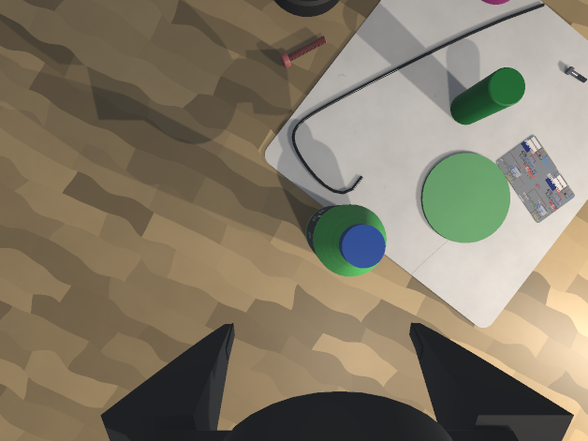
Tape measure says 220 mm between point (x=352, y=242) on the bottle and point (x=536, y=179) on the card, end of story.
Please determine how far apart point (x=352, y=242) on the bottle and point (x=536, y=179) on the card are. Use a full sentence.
Going straight from point (x=352, y=242) on the bottle to point (x=536, y=179) on the card covers 220 mm.
